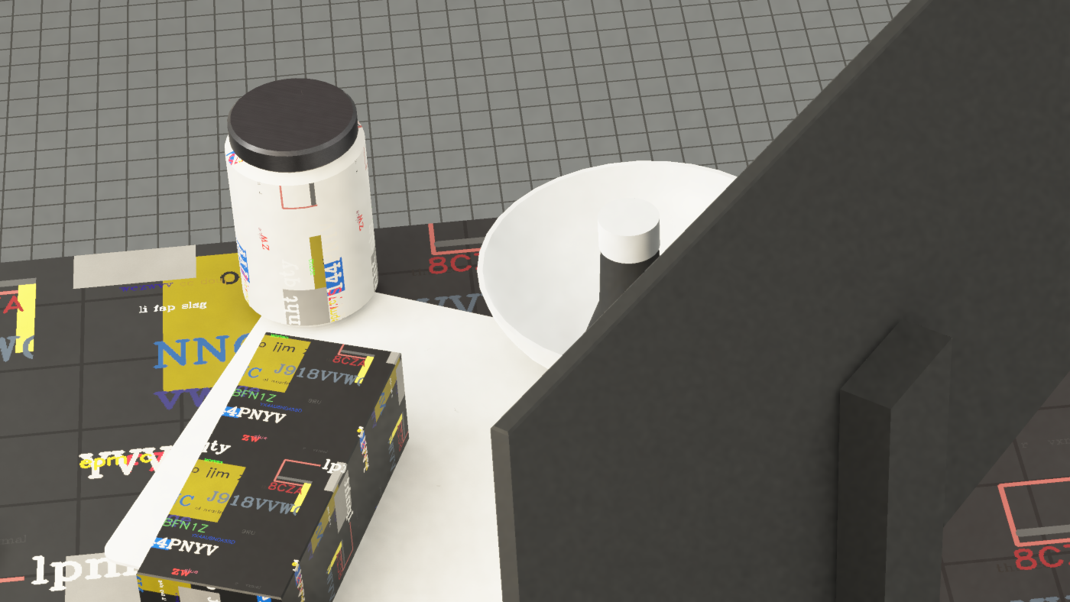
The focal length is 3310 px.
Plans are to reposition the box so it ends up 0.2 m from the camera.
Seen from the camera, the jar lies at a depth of 1.85 m.
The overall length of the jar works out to 0.14 m.
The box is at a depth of 1.72 m.
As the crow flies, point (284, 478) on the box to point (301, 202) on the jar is 0.19 m.
